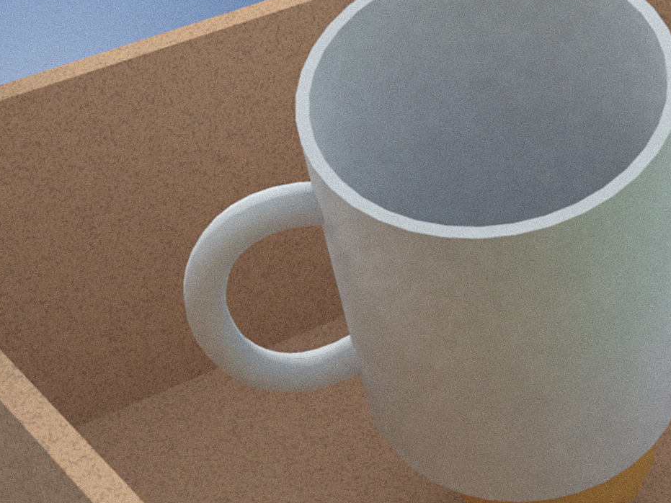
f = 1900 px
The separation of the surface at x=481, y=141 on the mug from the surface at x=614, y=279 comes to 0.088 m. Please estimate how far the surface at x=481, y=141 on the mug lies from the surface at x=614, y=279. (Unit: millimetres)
88 mm
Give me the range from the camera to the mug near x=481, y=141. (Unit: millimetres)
498 mm
